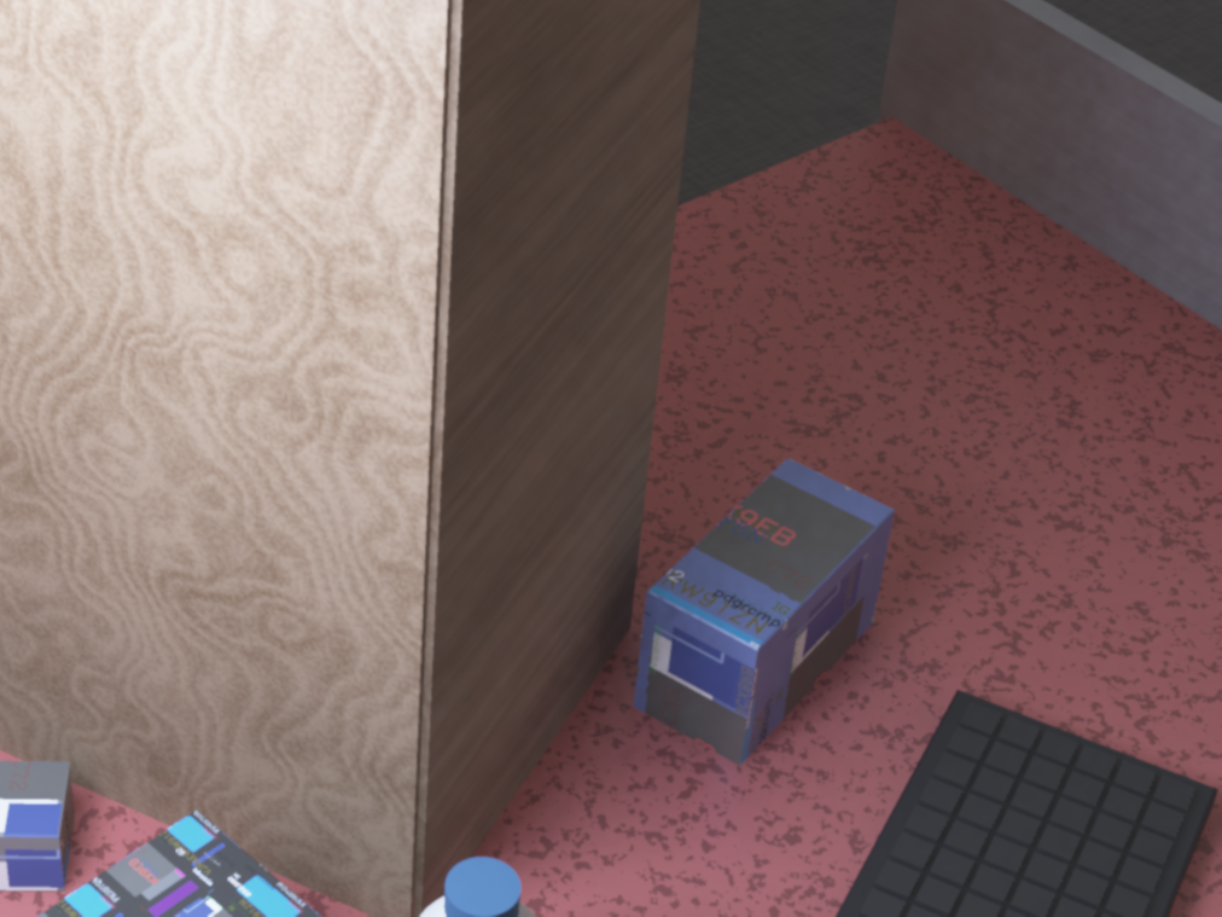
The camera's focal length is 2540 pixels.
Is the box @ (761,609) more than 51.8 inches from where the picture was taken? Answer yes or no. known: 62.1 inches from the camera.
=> yes
